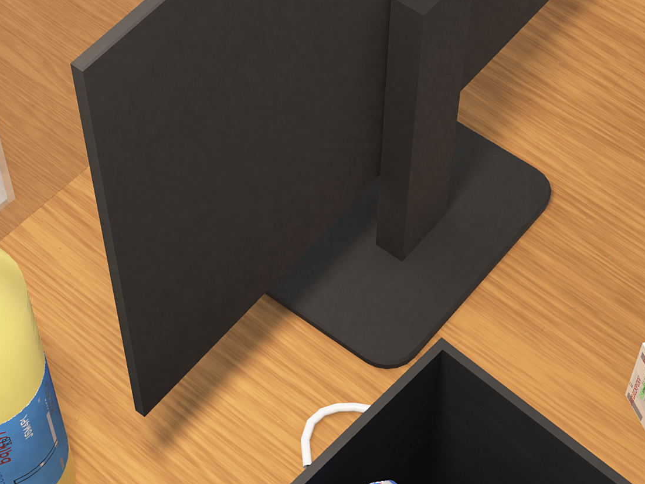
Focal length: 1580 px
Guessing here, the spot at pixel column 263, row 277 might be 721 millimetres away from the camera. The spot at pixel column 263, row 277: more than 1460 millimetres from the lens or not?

No.

